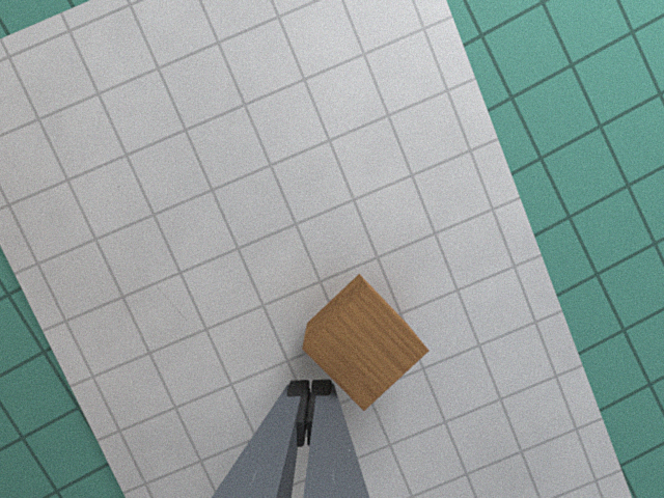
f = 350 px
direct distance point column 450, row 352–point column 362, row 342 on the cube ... 6 centimeters
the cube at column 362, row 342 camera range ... 12 centimeters
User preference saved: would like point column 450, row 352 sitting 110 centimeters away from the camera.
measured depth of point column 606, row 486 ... 16 centimeters
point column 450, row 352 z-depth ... 15 centimeters
